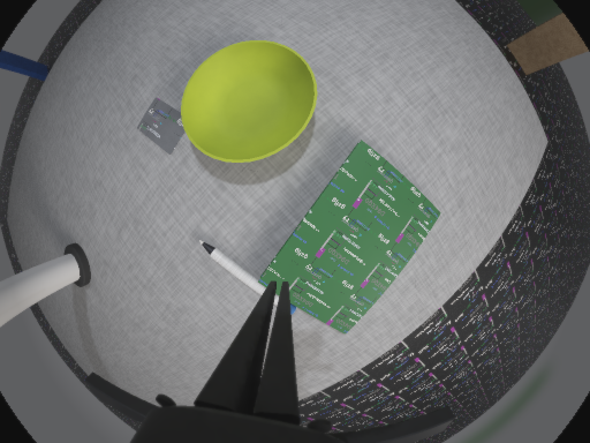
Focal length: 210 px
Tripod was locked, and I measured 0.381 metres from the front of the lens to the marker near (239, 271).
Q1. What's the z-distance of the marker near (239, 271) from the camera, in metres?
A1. 0.381

